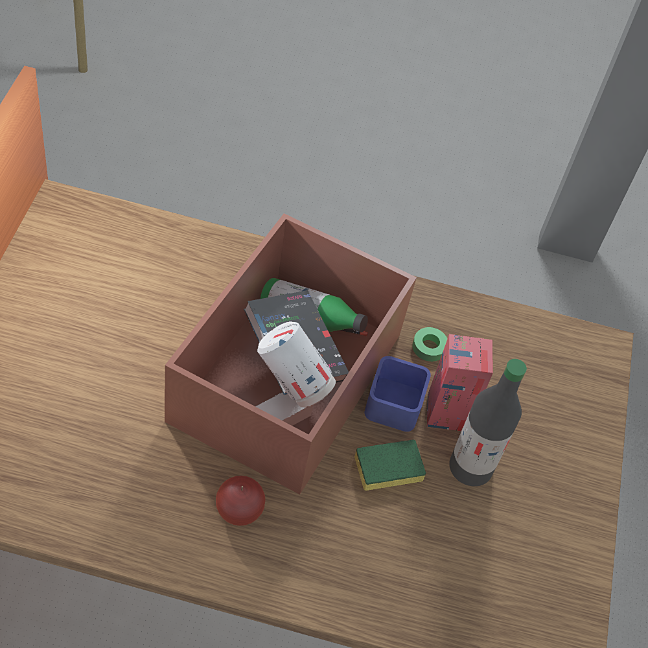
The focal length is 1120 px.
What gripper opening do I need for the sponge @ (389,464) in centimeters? 7 cm
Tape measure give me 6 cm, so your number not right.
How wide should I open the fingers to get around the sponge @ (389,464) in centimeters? 6 cm
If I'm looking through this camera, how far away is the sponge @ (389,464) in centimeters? 155 cm
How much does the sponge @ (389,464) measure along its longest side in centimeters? 9 cm
